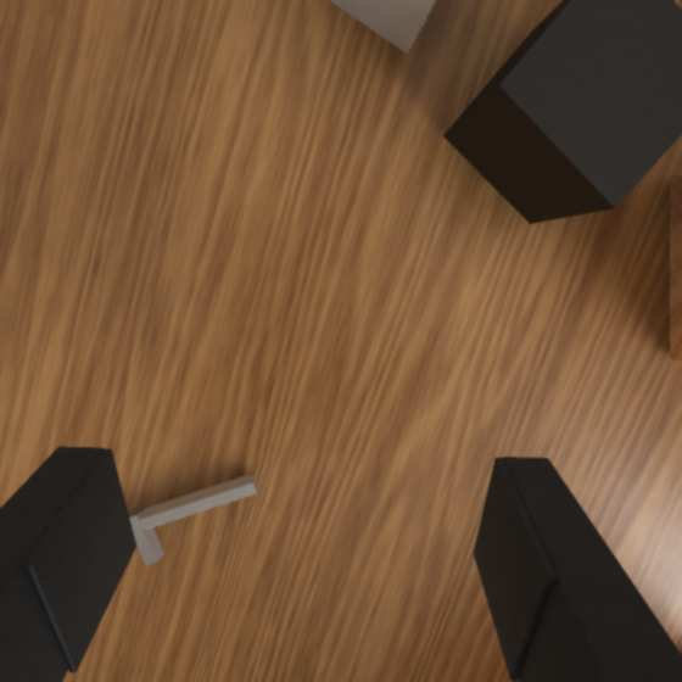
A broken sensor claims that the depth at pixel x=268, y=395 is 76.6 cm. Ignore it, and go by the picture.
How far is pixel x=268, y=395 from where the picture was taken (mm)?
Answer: 114mm
